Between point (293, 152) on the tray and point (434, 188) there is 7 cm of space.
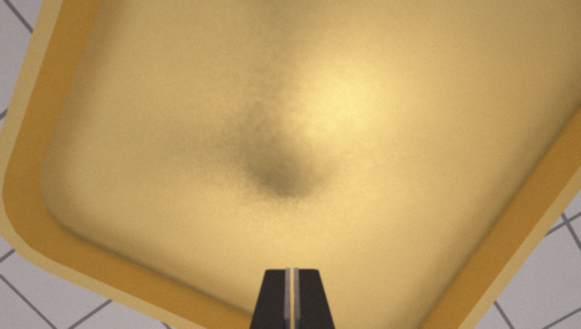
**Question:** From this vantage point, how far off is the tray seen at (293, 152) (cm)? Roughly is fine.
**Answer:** The camera is 14 cm from the tray seen at (293, 152).

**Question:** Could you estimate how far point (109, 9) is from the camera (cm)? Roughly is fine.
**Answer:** The camera is 13 cm from point (109, 9).

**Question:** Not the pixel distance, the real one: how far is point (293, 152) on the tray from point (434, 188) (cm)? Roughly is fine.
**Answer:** According to the information above, 7 cm.

